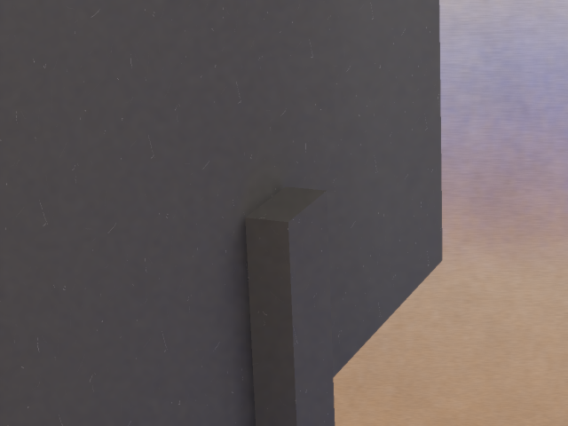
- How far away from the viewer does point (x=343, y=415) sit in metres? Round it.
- 1.71 m
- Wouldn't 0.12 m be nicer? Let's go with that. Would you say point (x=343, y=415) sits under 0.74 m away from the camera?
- no
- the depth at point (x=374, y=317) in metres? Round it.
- 1.14 m
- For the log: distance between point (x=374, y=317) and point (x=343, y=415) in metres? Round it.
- 0.58 m
